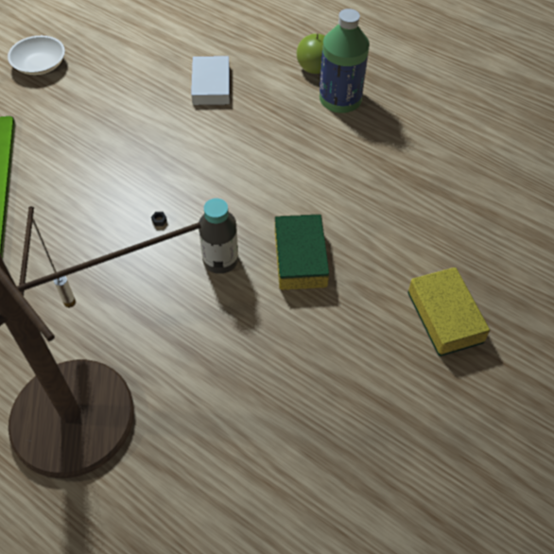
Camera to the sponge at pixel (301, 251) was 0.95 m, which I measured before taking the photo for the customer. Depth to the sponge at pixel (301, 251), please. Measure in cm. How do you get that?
Distance from the camera ≈ 95.0 cm (your figure)
Answer: 95.0 cm
